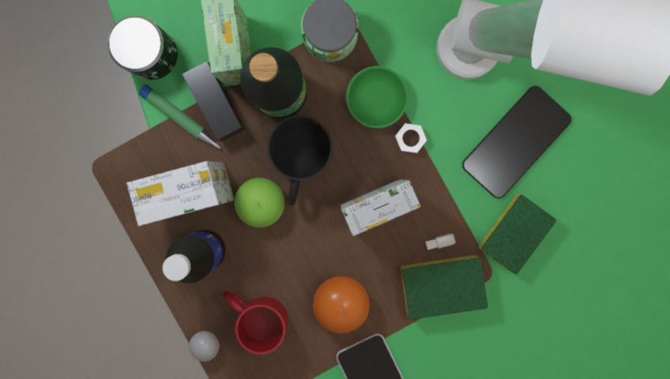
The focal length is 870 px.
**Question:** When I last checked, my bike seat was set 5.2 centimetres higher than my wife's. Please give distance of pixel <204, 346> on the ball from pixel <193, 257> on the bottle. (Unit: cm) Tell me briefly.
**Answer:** 19.6 centimetres

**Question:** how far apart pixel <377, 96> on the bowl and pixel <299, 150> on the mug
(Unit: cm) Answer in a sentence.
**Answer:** The distance is about 13.5 centimetres.

